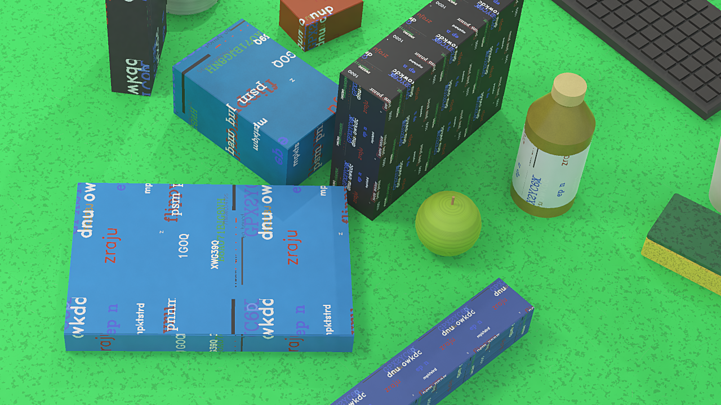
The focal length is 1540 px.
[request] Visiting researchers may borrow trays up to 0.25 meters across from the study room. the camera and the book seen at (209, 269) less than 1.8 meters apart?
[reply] Yes.
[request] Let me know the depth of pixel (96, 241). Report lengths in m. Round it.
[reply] 1.4 meters.
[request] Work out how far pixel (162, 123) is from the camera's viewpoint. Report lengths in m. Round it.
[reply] 1.5 meters.
